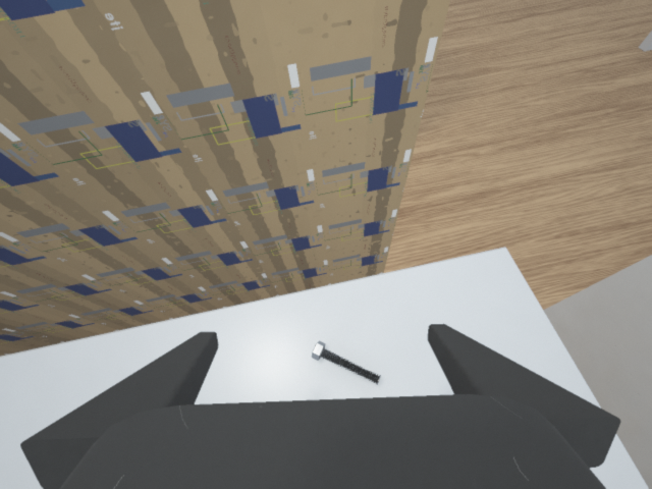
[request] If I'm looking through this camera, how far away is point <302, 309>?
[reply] 254 millimeters
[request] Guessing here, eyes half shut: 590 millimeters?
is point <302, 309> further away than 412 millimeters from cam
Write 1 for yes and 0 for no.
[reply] 0
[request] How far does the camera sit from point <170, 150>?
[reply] 375 millimeters
